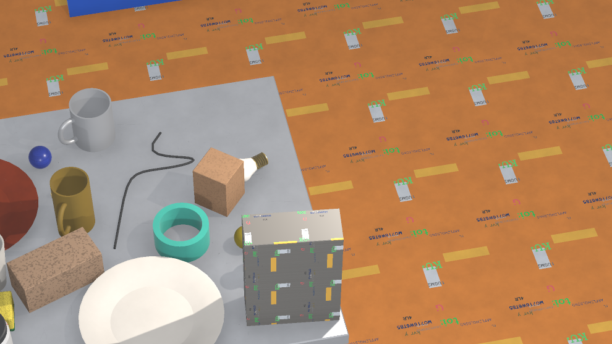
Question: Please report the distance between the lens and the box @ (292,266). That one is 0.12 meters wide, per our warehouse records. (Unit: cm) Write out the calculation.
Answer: Actual size ≈ 12.0 cm (your figure)
Endpoints: (243, 270), (341, 264)
Apparent size = √((341 - 243)² + (270 - 264)²) = 98 px
Focal length ≈ 1580 px
Depth = focal length · actual size / apparent size = 1580 · 12.0 / 98 = 193.5 cm
